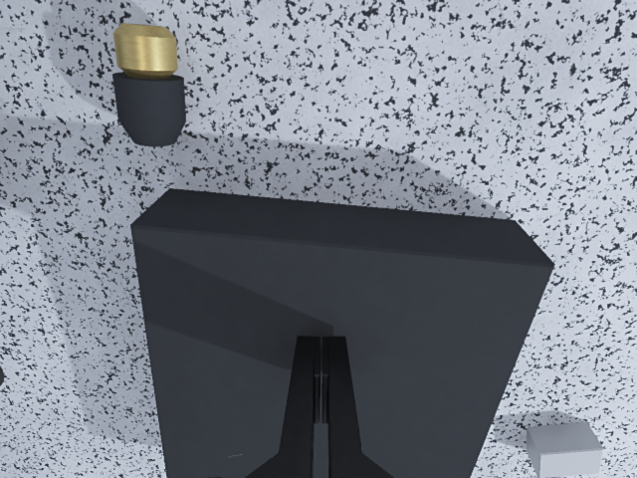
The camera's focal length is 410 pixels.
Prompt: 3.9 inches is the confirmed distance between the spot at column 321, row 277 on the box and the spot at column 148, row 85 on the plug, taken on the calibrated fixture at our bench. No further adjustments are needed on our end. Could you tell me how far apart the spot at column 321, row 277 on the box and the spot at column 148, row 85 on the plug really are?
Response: 3.9 inches

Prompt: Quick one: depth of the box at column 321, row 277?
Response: approximately 6.6 inches

